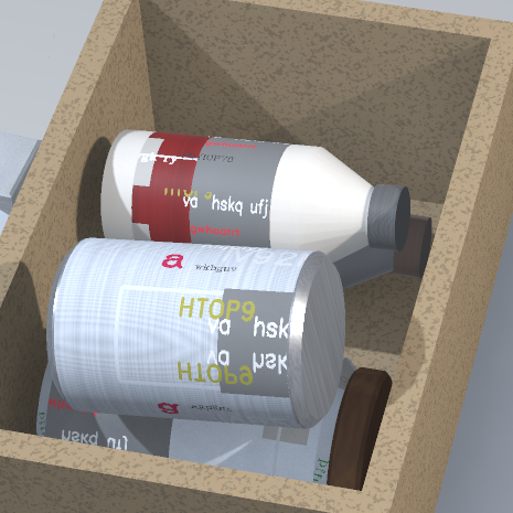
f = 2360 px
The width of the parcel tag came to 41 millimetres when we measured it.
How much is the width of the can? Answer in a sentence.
The span of the can from edge to edge is 73 millimetres.
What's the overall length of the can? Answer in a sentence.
Along its longest axis, the can measures 126 millimetres.
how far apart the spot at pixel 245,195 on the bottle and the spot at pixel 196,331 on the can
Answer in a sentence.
The vector from the spot at pixel 245,195 on the bottle to the spot at pixel 196,331 on the can has a length of 137 millimetres.
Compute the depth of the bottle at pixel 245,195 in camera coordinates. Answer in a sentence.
The range from the camera to the bottle at pixel 245,195 is 1075 millimetres.
